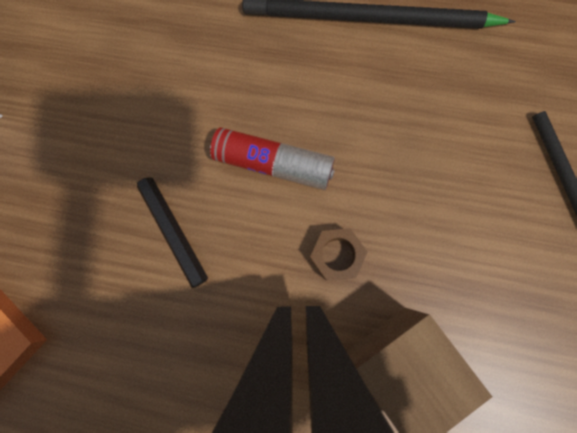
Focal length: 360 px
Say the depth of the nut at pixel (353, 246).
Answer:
approximately 138 millimeters
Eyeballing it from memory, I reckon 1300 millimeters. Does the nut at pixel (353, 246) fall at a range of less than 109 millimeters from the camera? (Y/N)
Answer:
N
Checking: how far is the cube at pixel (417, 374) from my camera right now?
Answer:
approximately 110 millimeters
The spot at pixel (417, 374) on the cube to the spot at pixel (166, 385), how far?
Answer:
approximately 96 millimeters
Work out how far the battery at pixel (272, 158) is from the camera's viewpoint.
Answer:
approximately 142 millimeters
